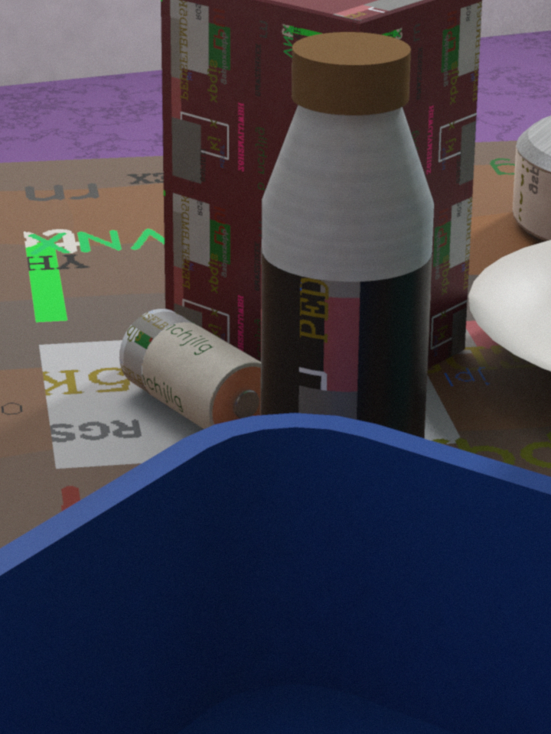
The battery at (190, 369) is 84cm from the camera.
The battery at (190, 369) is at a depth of 84cm.
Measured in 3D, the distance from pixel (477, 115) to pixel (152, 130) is 66.1cm.
